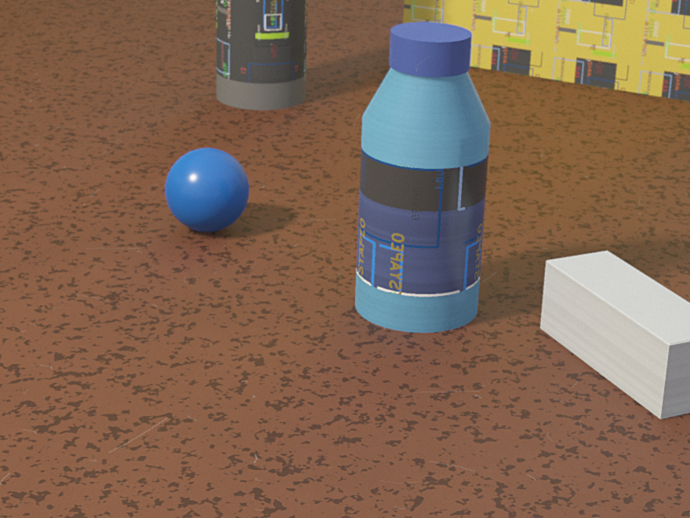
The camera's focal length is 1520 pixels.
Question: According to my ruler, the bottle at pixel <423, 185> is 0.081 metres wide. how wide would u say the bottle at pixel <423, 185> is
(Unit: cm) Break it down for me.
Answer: Real size = 8.1 cm (from the question)
There's nothing to calculate: the width is 8.1 cm.
